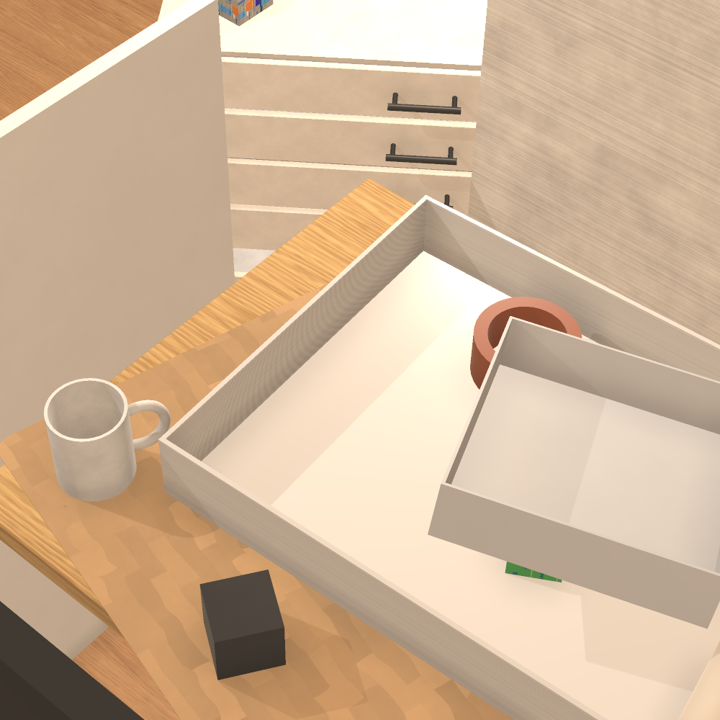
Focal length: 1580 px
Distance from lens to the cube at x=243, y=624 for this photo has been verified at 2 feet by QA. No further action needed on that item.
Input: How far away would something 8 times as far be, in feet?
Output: 16 feet
